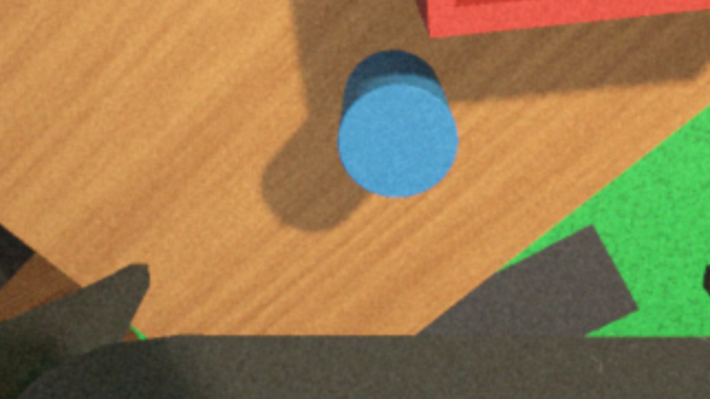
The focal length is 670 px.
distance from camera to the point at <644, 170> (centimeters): 27
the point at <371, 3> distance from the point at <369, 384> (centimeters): 21
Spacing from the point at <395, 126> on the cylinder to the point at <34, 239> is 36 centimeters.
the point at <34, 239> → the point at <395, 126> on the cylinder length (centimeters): 36
